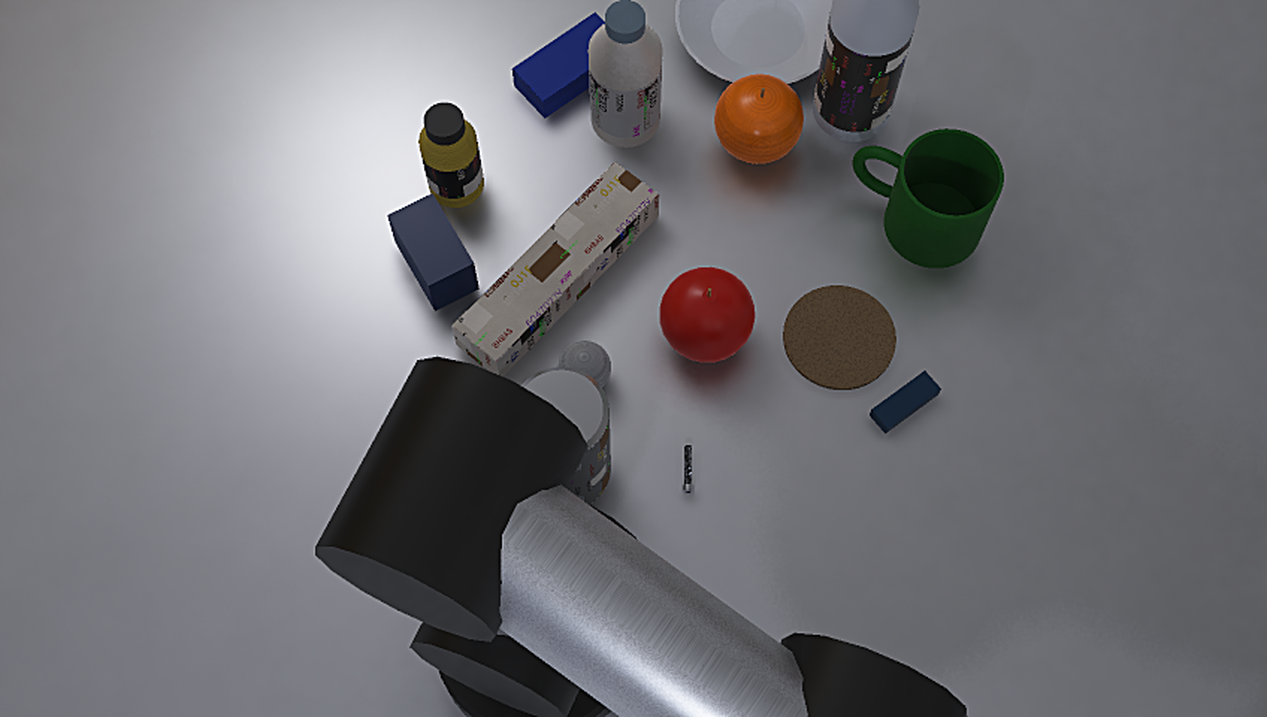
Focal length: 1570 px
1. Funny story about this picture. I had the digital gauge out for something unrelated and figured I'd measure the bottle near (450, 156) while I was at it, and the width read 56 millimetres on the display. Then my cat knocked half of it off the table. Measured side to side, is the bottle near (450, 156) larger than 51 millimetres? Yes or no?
Yes.
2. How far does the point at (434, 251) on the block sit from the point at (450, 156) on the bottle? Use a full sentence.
The direct distance between the point at (450, 156) on the bottle and the point at (434, 251) on the block works out to 95 millimetres.
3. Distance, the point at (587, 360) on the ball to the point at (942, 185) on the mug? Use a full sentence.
Between the point at (587, 360) on the ball and the point at (942, 185) on the mug, the distance is 429 millimetres.
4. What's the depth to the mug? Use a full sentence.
In camera coordinates, the mug has a depth of 1642 millimetres.
